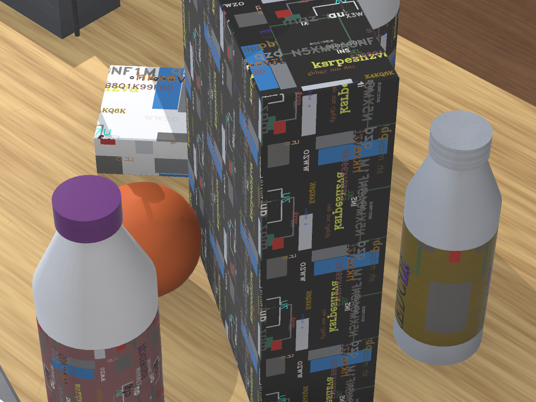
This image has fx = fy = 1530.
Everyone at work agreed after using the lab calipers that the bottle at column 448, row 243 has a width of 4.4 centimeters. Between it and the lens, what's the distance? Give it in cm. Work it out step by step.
True size = 4.4 cm (your figure)
Endpoints: (402, 233), (496, 242)
Size in the image = √((496 − 402)² + (242 − 233)²) = 94 px
Depth = focal length × true size / size in the image = 1530 × 4.4 / 94 = 71.6 cm
